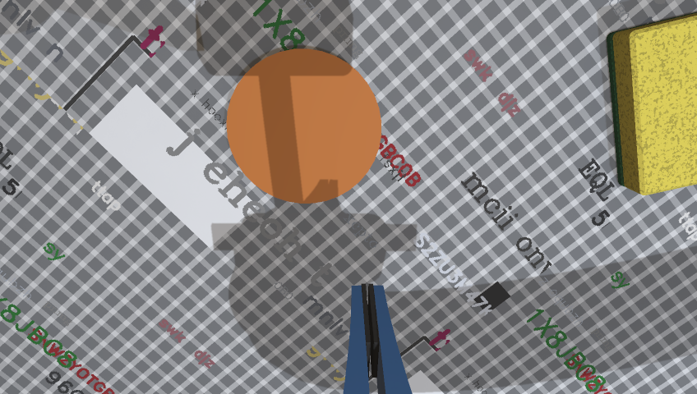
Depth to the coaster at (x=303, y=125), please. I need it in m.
About 0.295 m

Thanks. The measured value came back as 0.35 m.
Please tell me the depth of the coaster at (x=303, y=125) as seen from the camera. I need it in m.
0.35 m

